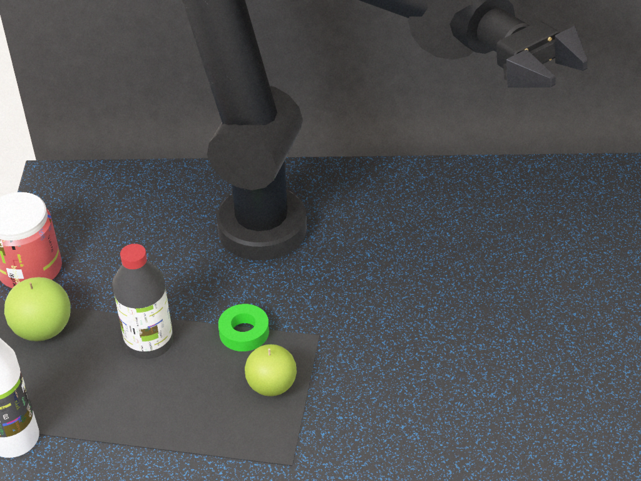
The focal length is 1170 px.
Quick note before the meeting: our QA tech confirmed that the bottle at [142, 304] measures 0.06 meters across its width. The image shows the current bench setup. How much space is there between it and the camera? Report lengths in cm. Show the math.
Actual size = 6.0 cm (given)
Endpoints: (116, 306), (167, 296)
Size in pixels = sqrt((167 - 116)^2 + (306 - 296)^2) = 52 px
Depth = focal length * actual size / size in pixels = 1170 * 6.0 / 52 = 135.0 cm
